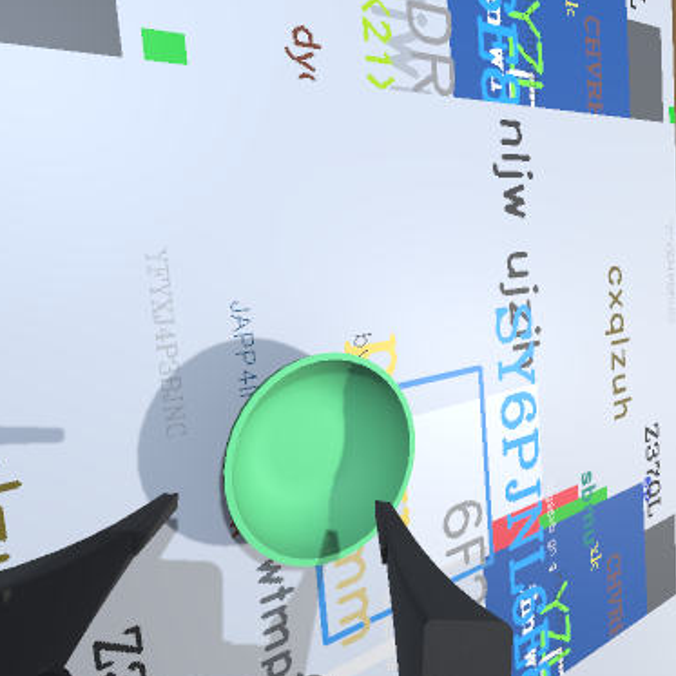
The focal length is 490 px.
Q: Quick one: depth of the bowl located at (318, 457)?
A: approx. 237 mm
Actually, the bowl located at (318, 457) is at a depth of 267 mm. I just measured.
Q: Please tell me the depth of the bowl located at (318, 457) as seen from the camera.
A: 267 mm
